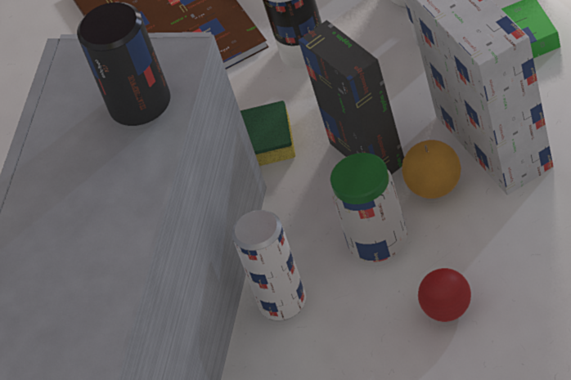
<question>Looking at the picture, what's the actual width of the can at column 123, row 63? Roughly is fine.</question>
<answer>6 centimetres</answer>
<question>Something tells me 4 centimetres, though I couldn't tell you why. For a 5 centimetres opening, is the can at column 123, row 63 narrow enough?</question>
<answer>No</answer>
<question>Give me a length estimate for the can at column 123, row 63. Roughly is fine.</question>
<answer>13 centimetres</answer>
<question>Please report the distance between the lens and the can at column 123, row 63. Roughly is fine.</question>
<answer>206 centimetres</answer>
